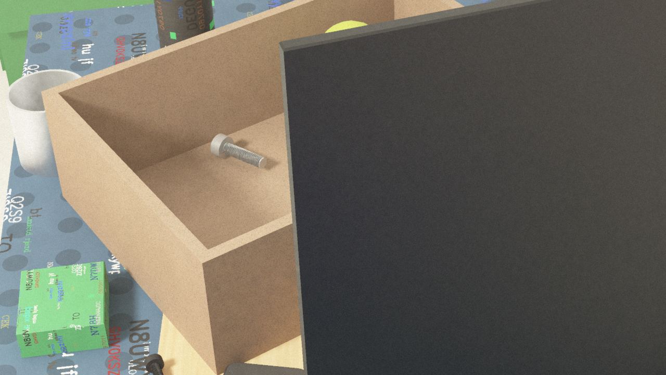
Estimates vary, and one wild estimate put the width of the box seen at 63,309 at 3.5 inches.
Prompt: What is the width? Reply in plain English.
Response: Looks like 3 inches.

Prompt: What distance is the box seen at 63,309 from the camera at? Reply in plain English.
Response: 43.4 inches from the camera.

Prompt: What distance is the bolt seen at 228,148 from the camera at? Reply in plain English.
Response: Approximately 50.9 inches.

